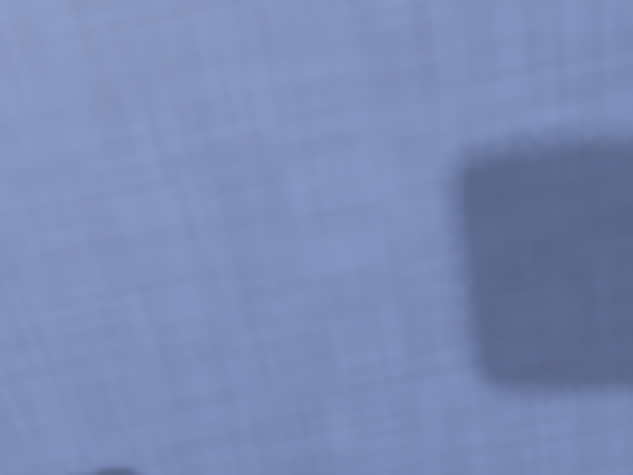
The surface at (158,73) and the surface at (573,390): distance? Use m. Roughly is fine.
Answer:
0.07 meters.
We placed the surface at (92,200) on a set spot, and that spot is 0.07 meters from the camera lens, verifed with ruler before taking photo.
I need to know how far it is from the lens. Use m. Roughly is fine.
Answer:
0.07 meters.
